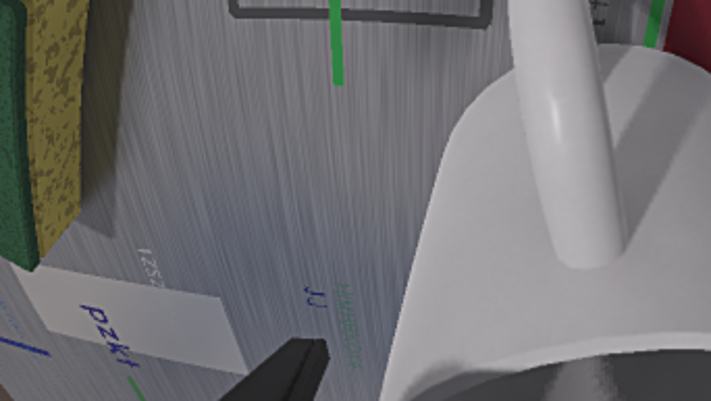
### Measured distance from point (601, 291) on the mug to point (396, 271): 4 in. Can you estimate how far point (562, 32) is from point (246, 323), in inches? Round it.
6 in.

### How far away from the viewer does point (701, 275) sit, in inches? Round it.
2 in.

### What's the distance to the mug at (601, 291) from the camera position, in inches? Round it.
2 in.

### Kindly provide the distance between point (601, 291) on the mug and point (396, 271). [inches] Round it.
4 in.

